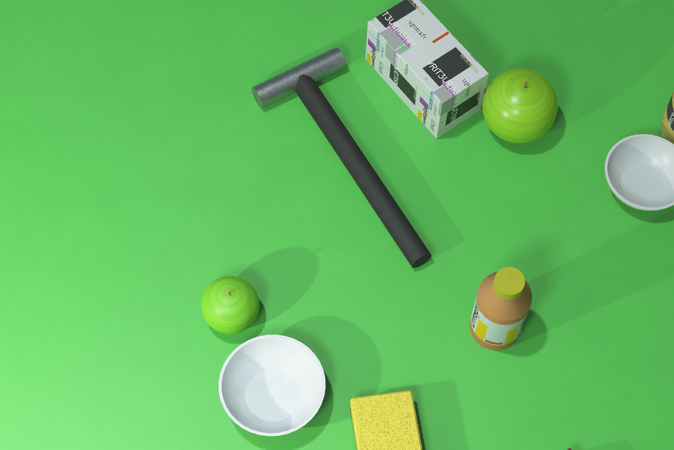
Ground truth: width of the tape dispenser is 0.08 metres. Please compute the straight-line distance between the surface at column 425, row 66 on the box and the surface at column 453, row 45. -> The segment joining the surface at column 425, row 66 on the box and the surface at column 453, row 45 has a length of 0.04 metres.
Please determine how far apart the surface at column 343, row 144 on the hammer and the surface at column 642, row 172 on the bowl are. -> The vector from the surface at column 343, row 144 on the hammer to the surface at column 642, row 172 on the bowl has a length of 0.34 metres.
